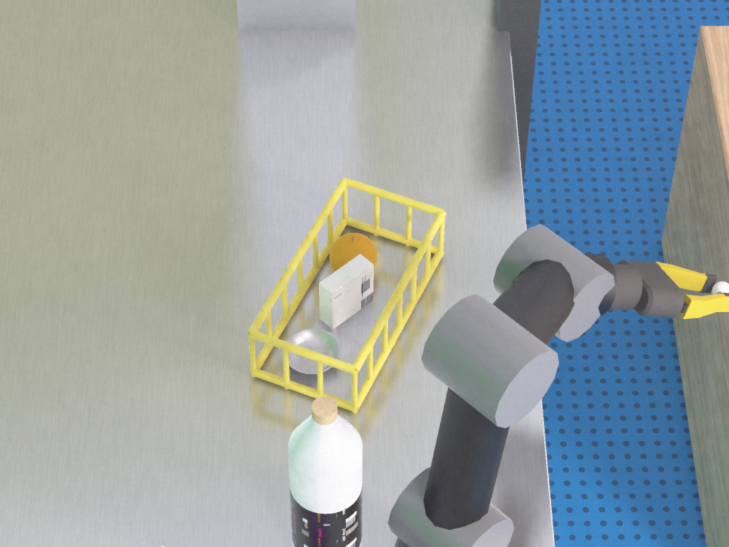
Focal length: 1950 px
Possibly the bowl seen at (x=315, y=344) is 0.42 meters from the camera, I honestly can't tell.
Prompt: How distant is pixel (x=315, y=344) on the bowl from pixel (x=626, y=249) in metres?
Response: 1.36 meters.

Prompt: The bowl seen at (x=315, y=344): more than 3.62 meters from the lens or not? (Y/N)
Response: N.

